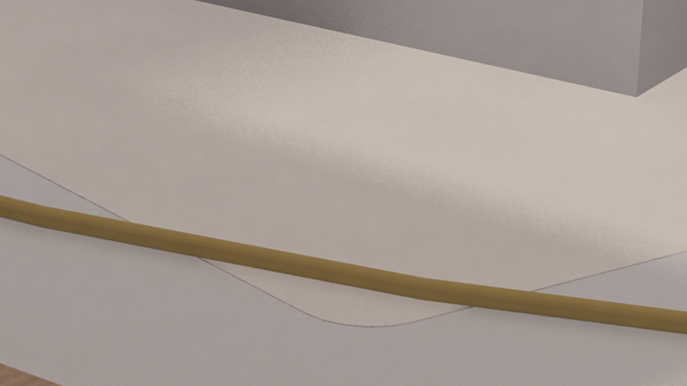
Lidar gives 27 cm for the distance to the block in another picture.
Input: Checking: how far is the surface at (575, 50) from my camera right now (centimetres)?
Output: About 79.7 cm
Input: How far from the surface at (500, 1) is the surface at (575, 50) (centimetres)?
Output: About 1.7 cm
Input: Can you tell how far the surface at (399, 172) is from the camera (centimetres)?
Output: About 74.9 cm
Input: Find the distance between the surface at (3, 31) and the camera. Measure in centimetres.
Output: About 81.3 cm
